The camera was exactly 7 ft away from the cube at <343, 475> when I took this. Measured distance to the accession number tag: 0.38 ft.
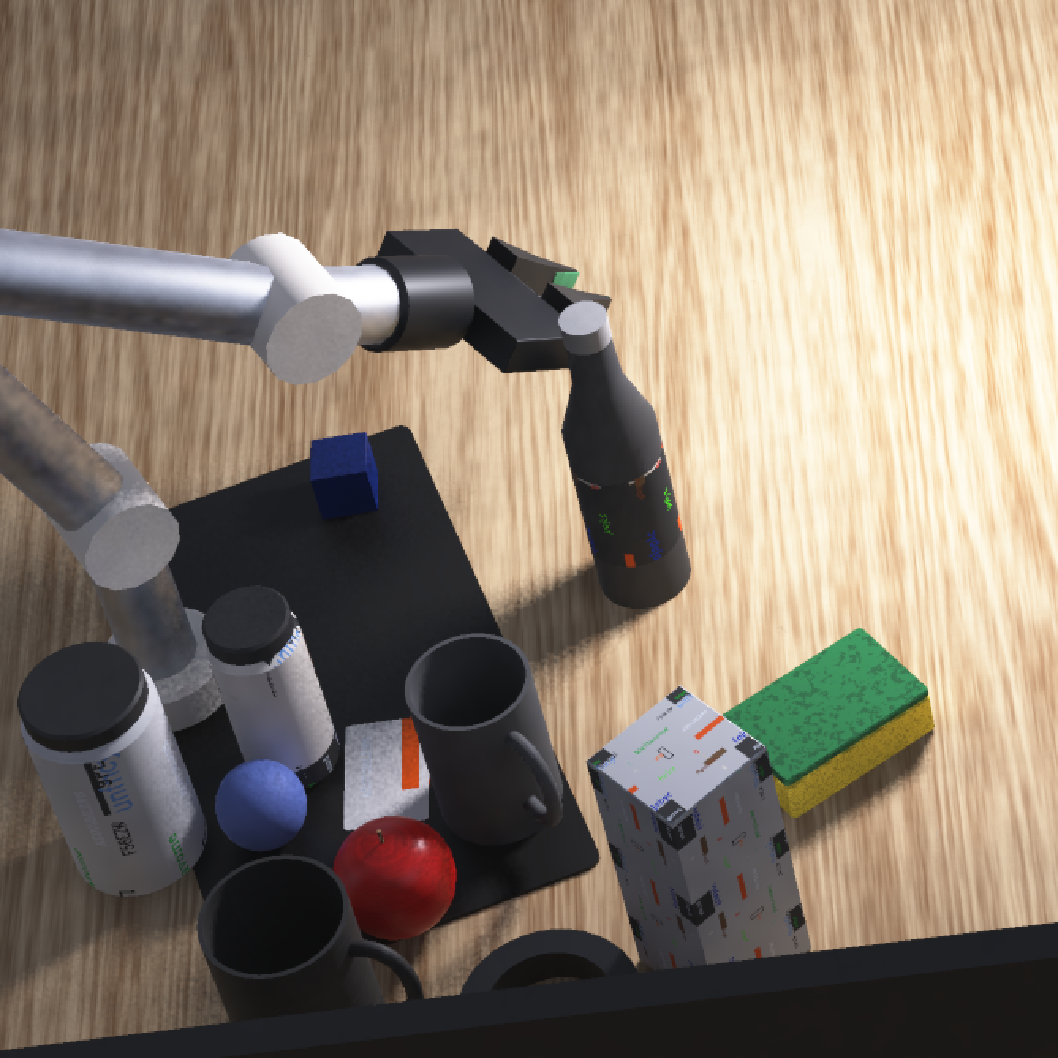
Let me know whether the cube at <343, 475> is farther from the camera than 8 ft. No
